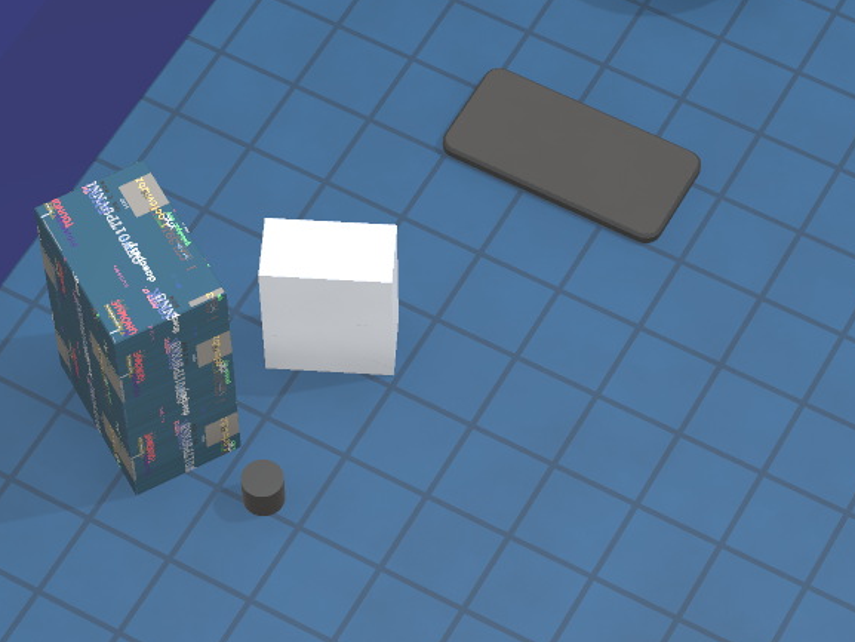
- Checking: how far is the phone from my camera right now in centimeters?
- Roughly 201 centimetres.
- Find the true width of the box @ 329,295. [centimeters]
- 7 centimetres, roughly.
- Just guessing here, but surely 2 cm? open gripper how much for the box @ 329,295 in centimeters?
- 7 centimetres wide.
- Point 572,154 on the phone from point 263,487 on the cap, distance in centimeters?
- Approximately 29 centimetres.
